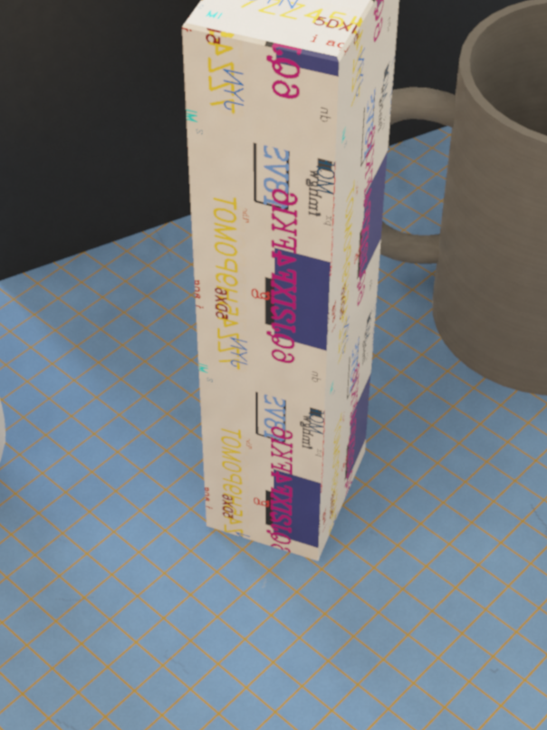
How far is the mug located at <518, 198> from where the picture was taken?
roughly 17.4 inches
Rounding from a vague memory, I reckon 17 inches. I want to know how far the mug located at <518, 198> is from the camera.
roughly 17.4 inches
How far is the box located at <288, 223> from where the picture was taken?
roughly 14 inches
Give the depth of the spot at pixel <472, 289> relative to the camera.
roughly 19 inches
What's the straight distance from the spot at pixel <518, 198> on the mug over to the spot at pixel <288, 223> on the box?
roughly 4.4 inches
